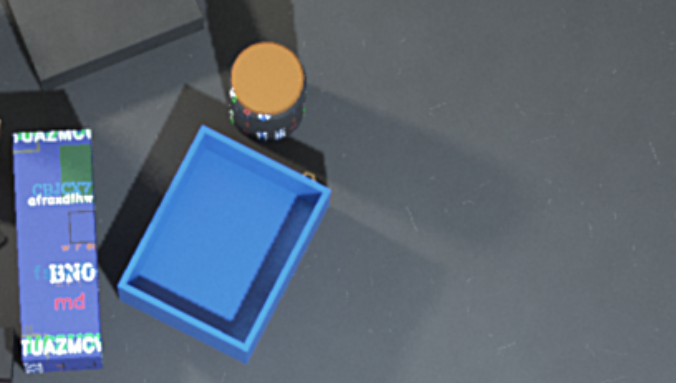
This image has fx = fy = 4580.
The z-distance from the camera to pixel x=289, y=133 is 397 centimeters.
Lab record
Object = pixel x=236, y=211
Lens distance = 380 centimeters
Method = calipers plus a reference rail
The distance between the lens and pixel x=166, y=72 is 382 centimeters.
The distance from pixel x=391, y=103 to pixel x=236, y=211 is 16 centimeters.
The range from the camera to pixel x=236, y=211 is 380 centimeters.
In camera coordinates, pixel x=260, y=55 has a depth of 371 centimeters.
